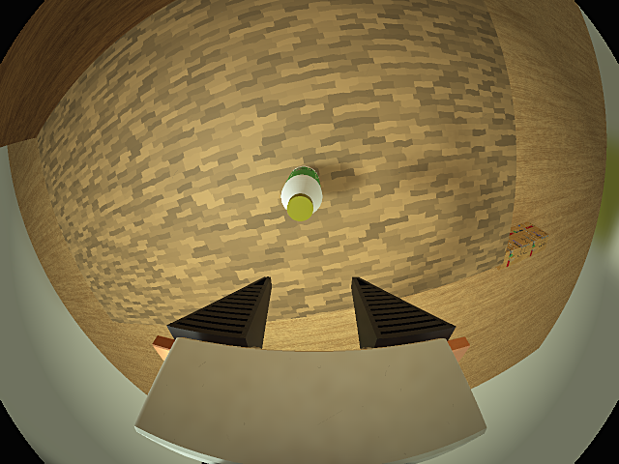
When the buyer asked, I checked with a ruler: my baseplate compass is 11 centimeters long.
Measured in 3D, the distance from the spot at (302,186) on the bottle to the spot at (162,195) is 35.1 centimeters.
